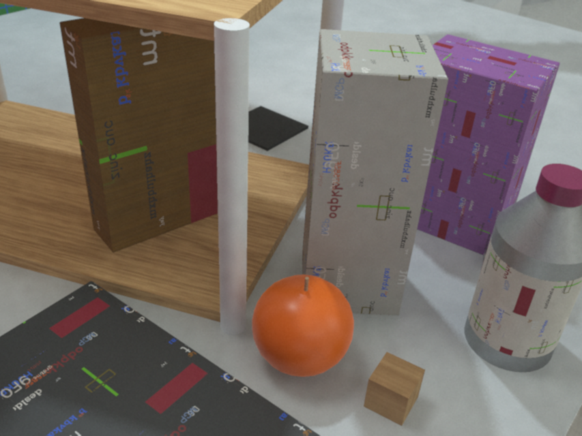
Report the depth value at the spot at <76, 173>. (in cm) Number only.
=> 60
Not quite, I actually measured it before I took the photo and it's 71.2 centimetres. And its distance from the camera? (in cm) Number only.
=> 71.2
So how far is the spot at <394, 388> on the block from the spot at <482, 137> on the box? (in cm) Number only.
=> 25.7
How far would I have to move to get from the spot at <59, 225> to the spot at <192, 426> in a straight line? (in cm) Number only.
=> 28.8
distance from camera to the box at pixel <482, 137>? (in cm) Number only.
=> 58.6
